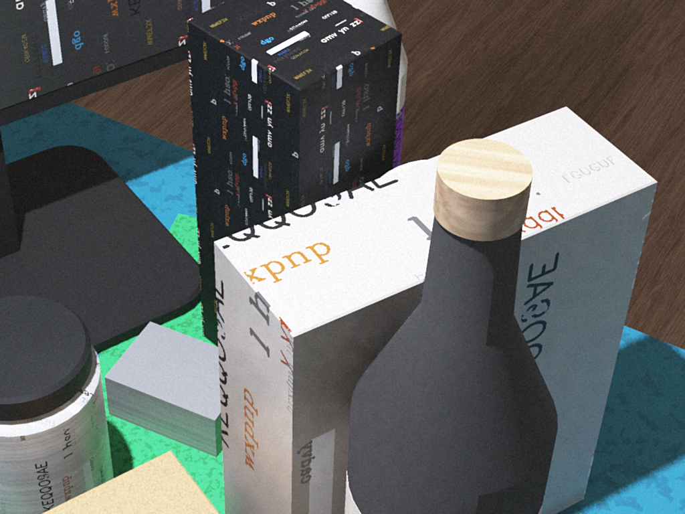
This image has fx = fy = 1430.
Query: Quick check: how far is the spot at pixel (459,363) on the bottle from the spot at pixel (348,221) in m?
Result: It comes to 0.103 m.
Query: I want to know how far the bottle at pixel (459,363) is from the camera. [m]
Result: Roughly 0.48 m from the viewpoint.
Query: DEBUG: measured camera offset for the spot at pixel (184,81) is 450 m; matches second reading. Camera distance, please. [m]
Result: It looks closer to 2.462 m, so I'd double-check that 450 m.
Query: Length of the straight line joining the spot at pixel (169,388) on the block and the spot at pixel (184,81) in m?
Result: Just about 1.772 m.
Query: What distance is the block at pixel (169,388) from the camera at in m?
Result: Estimated at 0.738 m.
